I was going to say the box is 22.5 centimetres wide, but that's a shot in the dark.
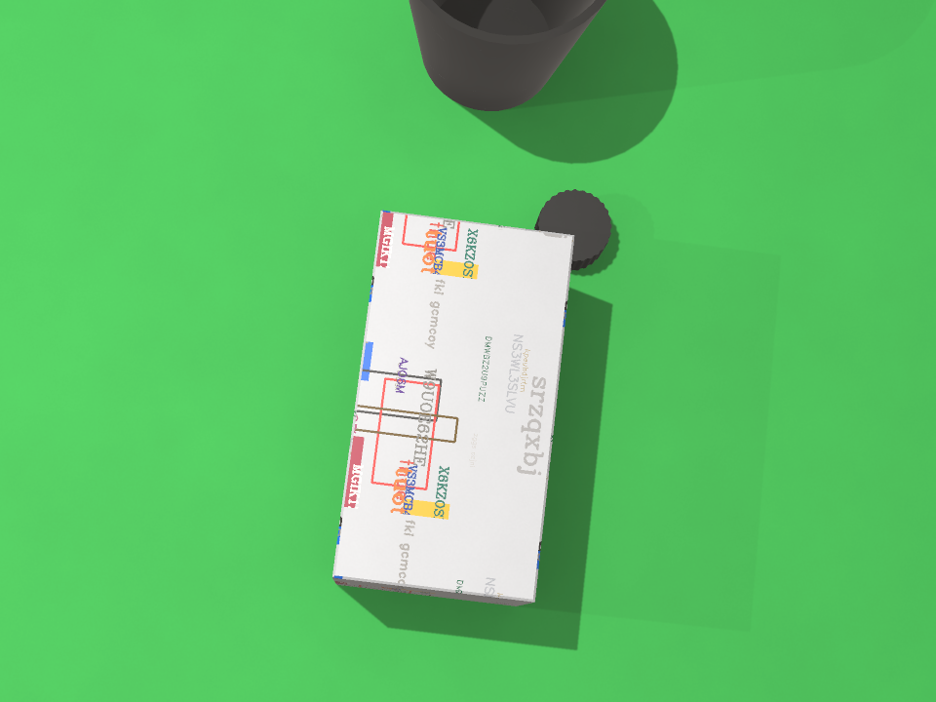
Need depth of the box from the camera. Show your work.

Physical size ≈ 6.7 cm
Edges: (355, 396), (554, 421)
Size in the image = √((554 − 355)² + (421 − 396)²) = 201 px
Focal length ≈ 1560 px
Distance from the camera = focal length × physical size ÷ size in the image = 1560 × 6.7 ÷ 201 = 52.0 cm
